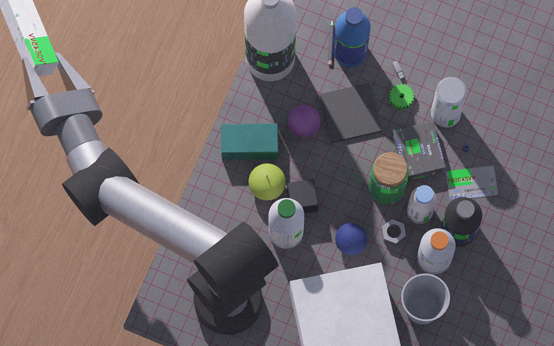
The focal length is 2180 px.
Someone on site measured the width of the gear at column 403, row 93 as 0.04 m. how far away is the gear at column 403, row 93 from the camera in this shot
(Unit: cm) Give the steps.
Real size ≈ 4.0 cm (given)
Edge pixels: (389, 95), (413, 98)
Apparent size = √((413 − 389)² + (98 − 95)²) = 24 px
Distance = focal length × real size / apparent size = 2180 × 4.0 / 24 = 363.3 cm
